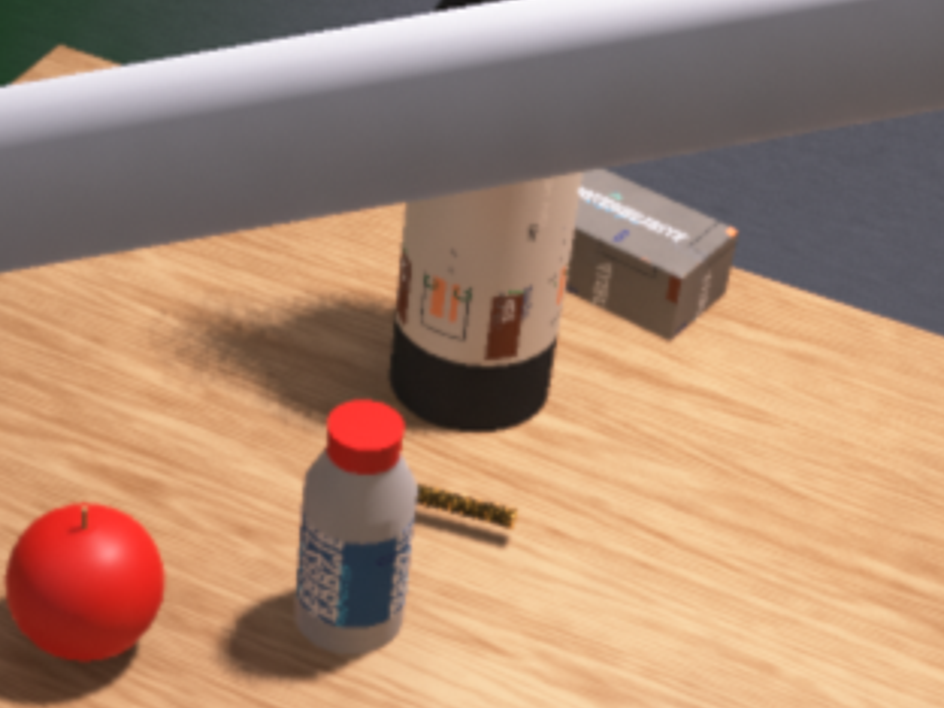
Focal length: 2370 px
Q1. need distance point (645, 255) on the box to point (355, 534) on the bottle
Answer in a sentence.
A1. They're about 10.9 inches apart.

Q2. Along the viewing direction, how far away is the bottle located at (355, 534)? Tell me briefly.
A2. Roughly 36.8 inches from the viewpoint.

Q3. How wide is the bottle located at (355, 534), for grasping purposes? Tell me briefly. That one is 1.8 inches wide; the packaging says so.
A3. 1.8 inches

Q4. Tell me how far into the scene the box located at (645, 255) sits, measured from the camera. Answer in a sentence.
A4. The depth is 46.2 inches.

